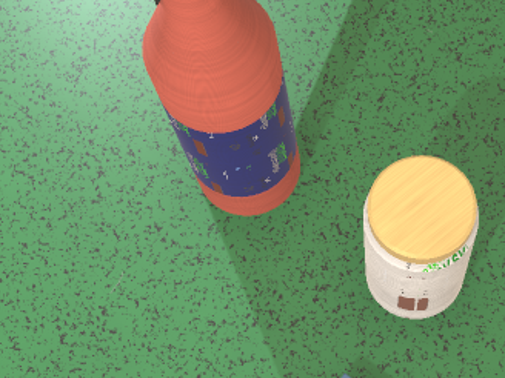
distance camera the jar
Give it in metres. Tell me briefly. Roughly 0.624 m.
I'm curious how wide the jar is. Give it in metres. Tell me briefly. 0.066 m or so.
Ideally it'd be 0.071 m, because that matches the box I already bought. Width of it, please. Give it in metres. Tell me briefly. Roughly 0.066 m.
